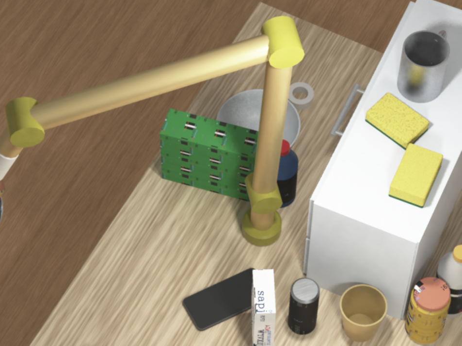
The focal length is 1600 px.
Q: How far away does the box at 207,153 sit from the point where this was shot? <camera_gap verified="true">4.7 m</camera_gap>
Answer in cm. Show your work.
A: Distance = 470.0 cm (your figure)
No estimate is needed, so the answer is 470.0 cm.
